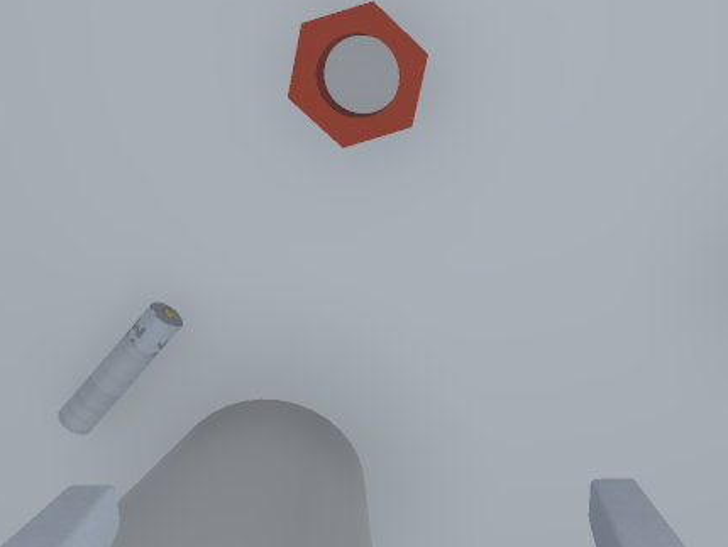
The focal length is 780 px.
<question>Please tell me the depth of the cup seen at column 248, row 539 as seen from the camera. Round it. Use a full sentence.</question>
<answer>Measured from the camera, the cup seen at column 248, row 539 is 16 centimetres away.</answer>
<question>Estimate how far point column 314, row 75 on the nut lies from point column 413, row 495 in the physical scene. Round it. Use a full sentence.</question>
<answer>In the real scene, point column 314, row 75 on the nut and point column 413, row 495 are separated by 13 centimetres, point to point.</answer>
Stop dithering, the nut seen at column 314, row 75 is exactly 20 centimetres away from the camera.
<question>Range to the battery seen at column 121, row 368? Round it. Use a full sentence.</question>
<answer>In camera coordinates, the battery seen at column 121, row 368 has a depth of 23 centimetres.</answer>
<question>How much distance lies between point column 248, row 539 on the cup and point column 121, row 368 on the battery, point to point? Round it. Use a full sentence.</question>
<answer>A string stretched from point column 248, row 539 on the cup to point column 121, row 368 on the battery would measure 9 centimetres.</answer>
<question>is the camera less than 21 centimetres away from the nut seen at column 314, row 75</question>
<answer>yes</answer>
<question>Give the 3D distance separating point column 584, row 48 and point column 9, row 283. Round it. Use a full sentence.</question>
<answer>Taking depth into account, point column 584, row 48 and point column 9, row 283 are 18 centimetres apart.</answer>
